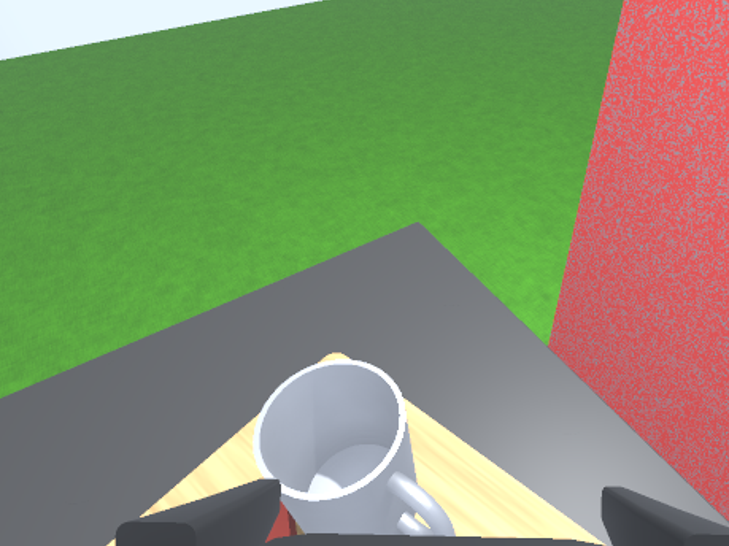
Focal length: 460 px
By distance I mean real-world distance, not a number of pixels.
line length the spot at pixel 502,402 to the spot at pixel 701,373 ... 0.42 meters
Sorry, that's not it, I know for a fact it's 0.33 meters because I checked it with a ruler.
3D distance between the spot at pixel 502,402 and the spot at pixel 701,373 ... 0.33 meters
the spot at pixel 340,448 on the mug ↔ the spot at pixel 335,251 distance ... 1.15 meters
